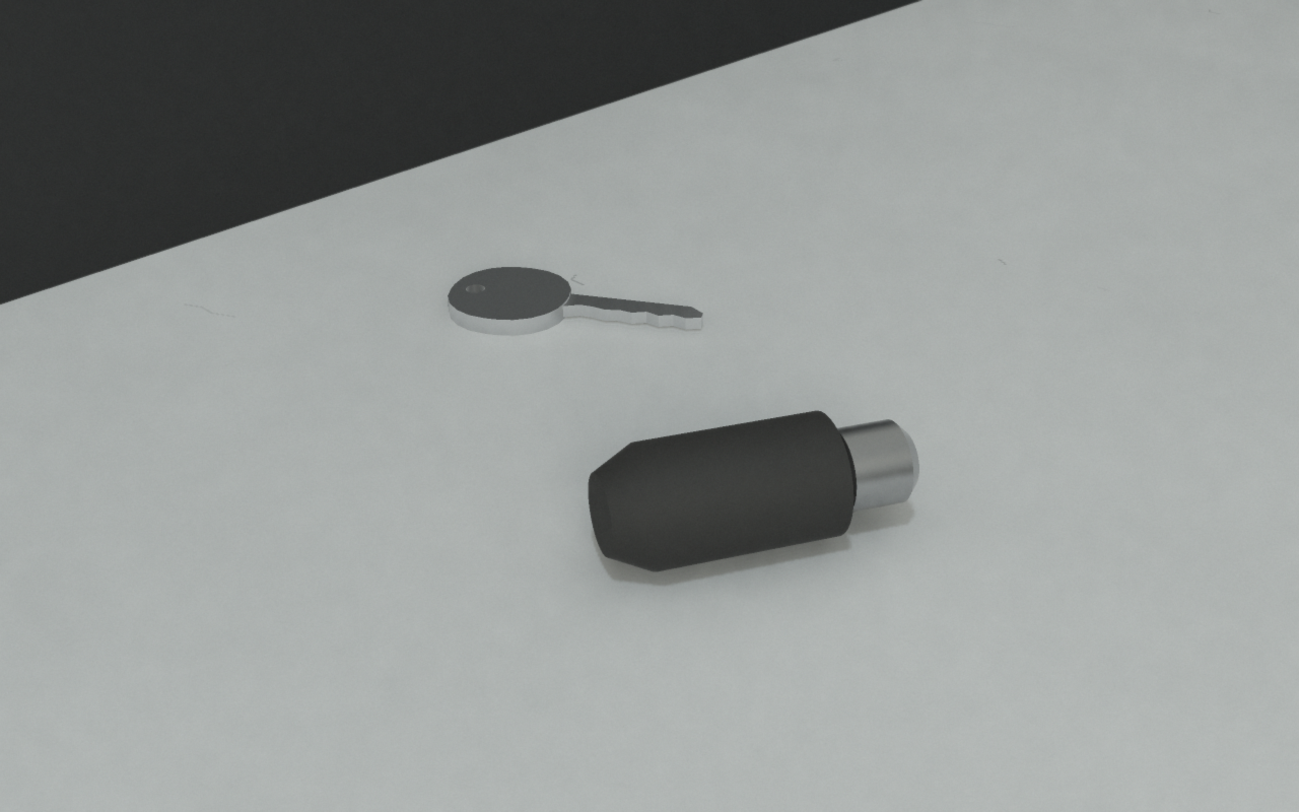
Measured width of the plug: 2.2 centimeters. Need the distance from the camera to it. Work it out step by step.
Real size ≈ 2.2 cm (your figure)
Edge pixels: (743, 423), (765, 550)
Size in the image = √((765 − 743)² + (550 − 423)²) = 129 px
Focal length ≈ 1540 px
Depth = focal length × real size / size in the image = 1540 × 2.2 / 129 = 26.3 cm
